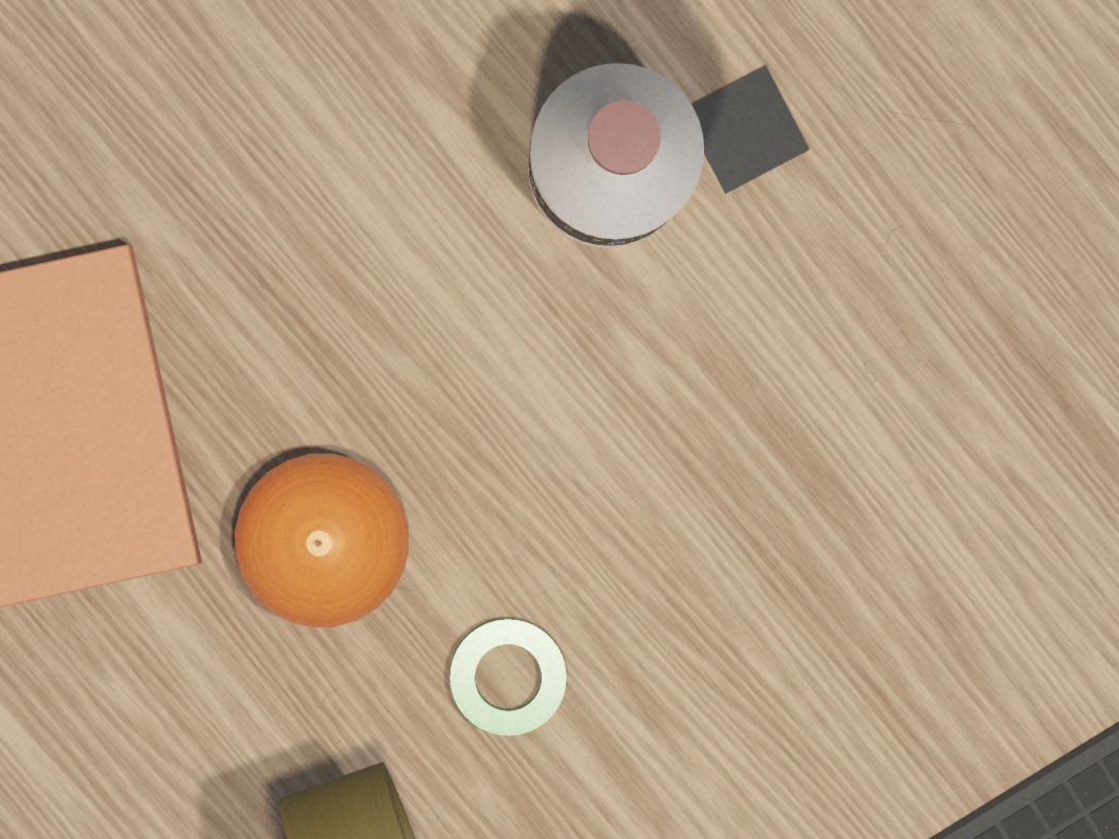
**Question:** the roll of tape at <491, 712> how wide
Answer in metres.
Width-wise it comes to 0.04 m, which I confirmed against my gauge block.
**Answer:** 0.04 m

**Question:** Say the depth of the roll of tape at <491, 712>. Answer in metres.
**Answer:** 1.59 m

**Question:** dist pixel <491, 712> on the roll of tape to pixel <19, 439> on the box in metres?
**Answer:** 0.19 m

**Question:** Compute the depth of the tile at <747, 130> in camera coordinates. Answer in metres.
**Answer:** 1.59 m

